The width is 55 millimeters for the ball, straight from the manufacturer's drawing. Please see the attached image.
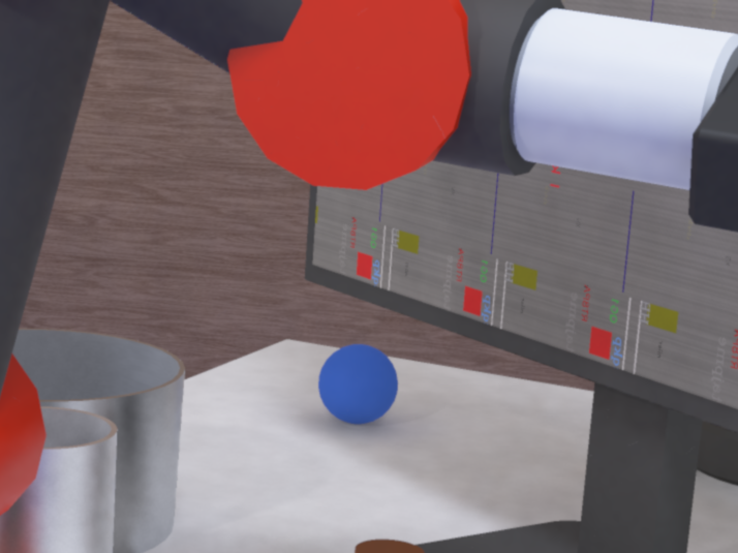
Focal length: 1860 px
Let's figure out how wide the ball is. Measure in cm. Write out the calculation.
Actual span = 5.5 cm (as stated)
No estimate is needed, so the answer is 5.5 cm.
